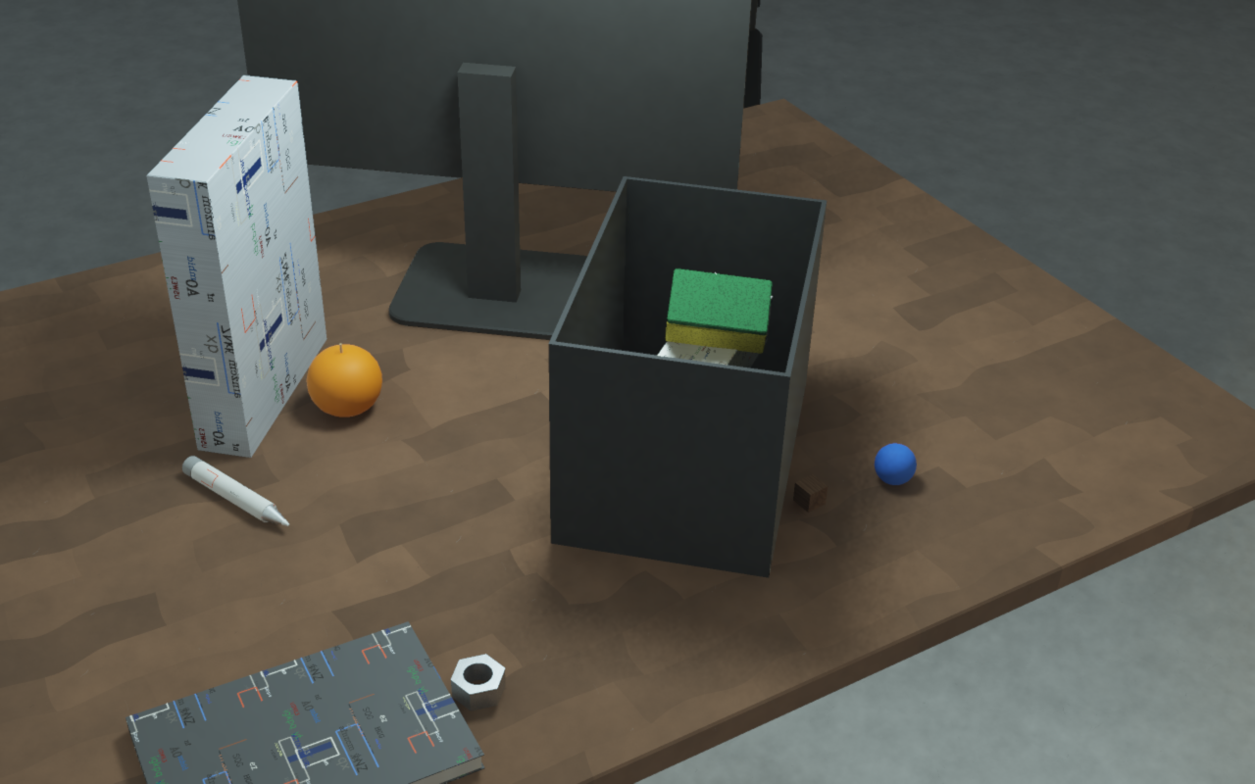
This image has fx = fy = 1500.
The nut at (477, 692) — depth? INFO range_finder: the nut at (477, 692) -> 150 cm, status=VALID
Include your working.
Distance from the camera ≈ 150.0 cm (your figure)
There's nothing to calculate: the depth is 150.0 cm.
